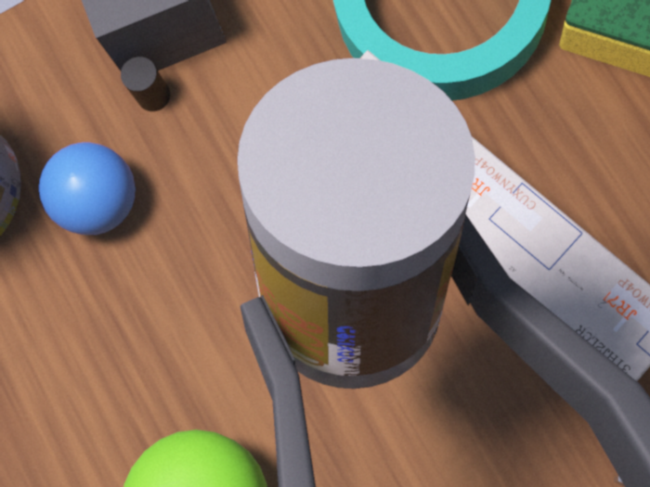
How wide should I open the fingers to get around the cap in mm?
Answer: roughly 16 mm
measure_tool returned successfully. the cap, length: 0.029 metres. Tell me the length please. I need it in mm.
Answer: 29 mm
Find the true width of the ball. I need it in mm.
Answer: roughly 41 mm
